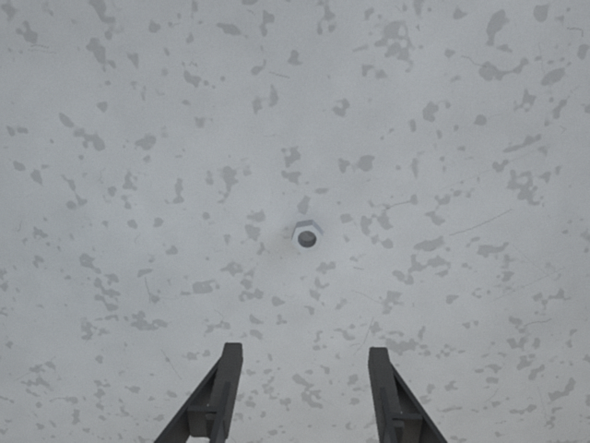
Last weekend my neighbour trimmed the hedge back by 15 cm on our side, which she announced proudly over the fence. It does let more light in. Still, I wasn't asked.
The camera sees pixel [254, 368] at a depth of 24 cm.
